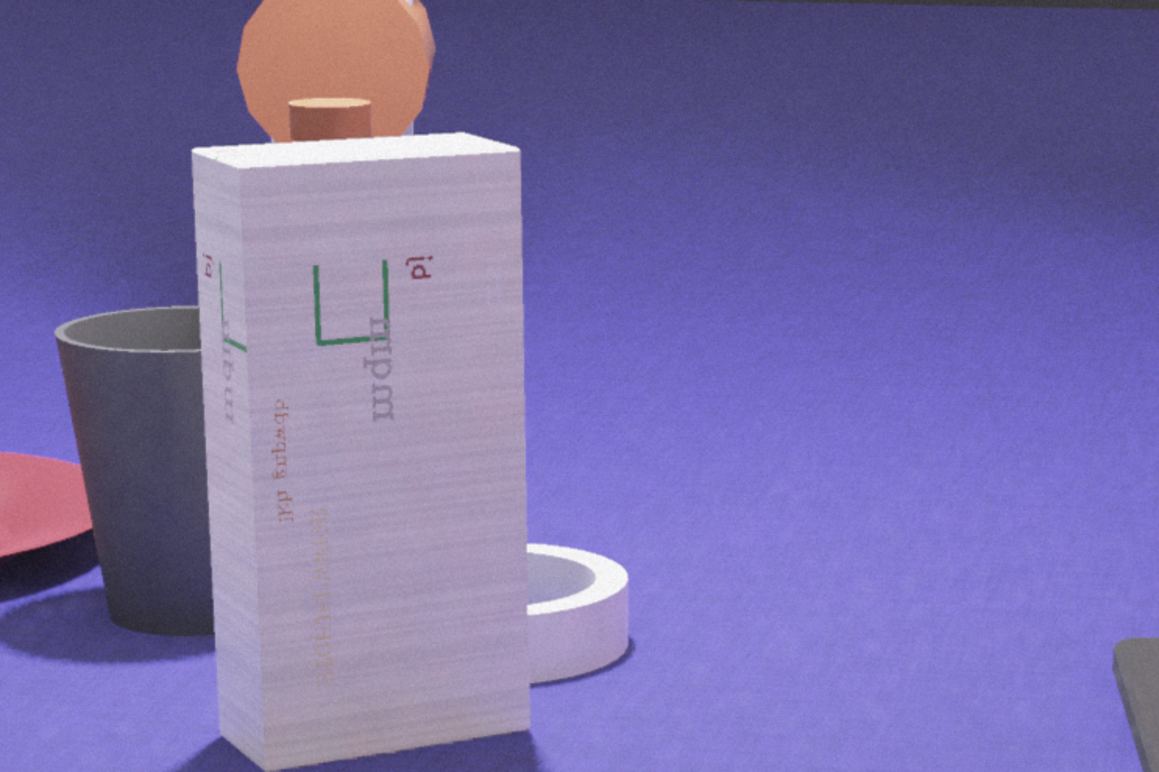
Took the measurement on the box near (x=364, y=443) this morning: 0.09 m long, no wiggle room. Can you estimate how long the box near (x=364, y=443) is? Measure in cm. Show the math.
True size = 9.0 cm, as given
Answer: 9.0 cm
